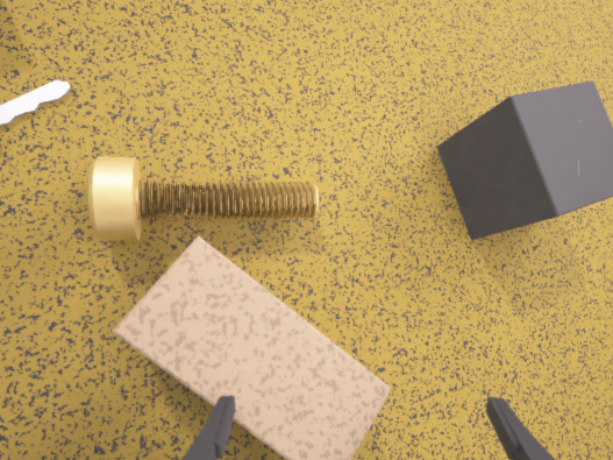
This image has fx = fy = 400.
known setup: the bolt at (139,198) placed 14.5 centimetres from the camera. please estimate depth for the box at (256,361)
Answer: 12 centimetres.
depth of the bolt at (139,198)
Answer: 14.5 centimetres.
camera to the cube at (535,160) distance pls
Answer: 16.1 centimetres.
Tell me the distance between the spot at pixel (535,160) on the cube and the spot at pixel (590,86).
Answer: 5.6 centimetres.
